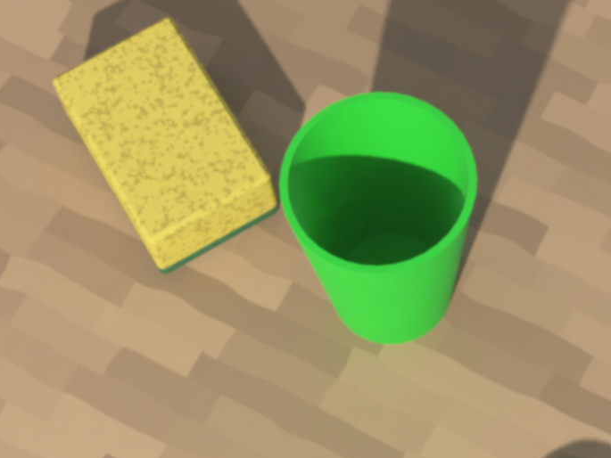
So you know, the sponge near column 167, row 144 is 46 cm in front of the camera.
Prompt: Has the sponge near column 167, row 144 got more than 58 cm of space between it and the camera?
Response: No.

